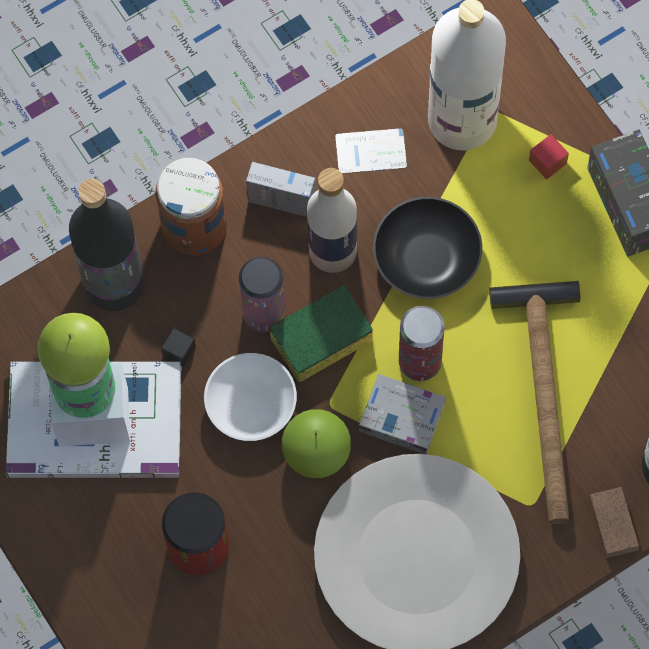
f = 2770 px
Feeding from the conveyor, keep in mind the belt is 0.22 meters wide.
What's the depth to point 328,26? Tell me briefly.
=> Around 4.45 meters.
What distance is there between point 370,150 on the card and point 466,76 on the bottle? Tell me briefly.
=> The distance is about 0.25 meters.
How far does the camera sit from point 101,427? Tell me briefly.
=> Point 101,427 sits about 3.31 meters away.
